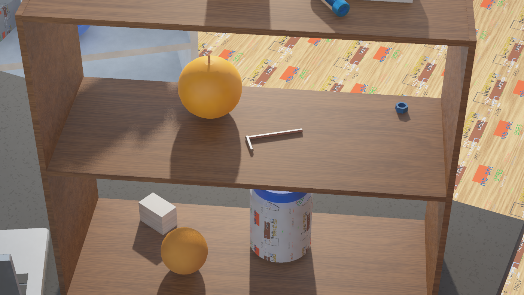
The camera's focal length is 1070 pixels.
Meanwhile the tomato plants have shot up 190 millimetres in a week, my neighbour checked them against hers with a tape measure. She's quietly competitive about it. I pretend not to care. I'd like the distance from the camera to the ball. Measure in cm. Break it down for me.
Physical size ≈ 5.5 cm
Endpoints: (160, 251), (207, 251)
Apparent size = 207 - 160 = 47 px
Distance = focal length × physical size / apparent size = 1070 × 5.5 / 47 = 125.2 cm
